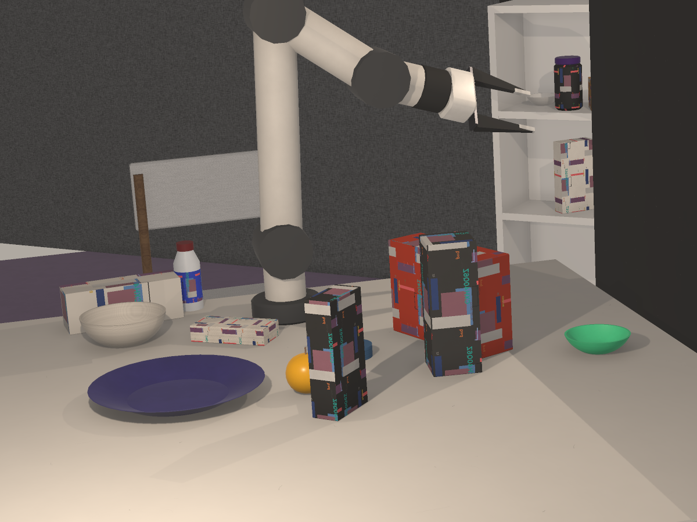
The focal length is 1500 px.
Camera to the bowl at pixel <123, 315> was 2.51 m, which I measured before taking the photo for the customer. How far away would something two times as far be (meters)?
Going by the figure you gave, it's 5.02 m.
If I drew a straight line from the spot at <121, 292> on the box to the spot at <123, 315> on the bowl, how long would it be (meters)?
Straight line: 0.05 m.
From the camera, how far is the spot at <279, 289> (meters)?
2.5 m.
